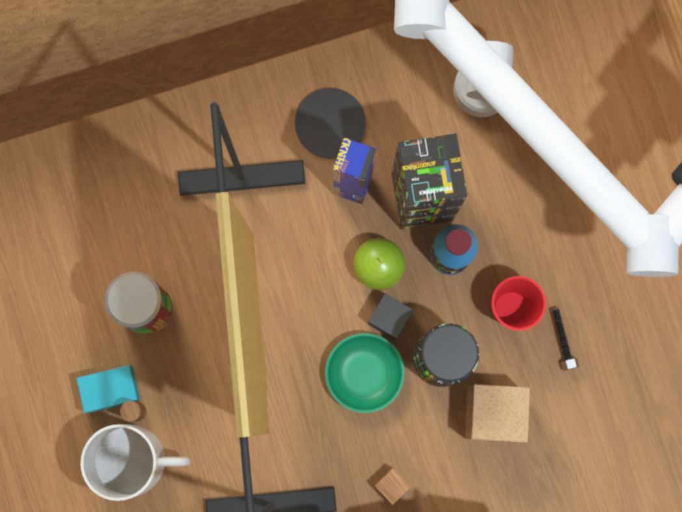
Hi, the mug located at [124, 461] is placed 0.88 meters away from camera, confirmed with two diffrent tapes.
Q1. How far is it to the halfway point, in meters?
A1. 0.44 meters

